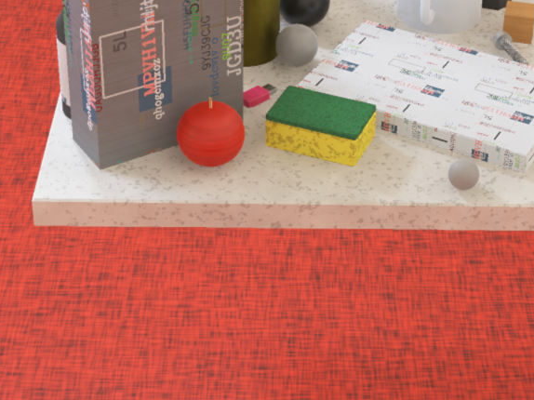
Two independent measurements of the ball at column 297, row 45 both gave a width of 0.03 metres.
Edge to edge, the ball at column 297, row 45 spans 0.03 metres.
